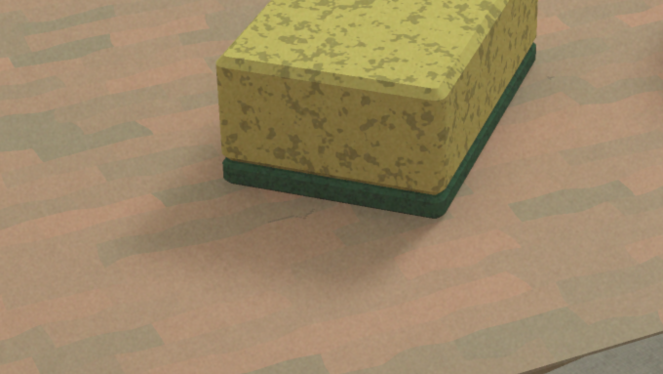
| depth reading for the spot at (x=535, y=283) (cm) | 41.7 |
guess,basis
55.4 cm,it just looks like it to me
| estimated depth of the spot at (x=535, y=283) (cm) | 41.7 |
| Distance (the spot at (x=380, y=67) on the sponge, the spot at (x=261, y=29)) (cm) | 3.5 |
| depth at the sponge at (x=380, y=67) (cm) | 43.3 |
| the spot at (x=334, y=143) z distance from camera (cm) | 43.9 |
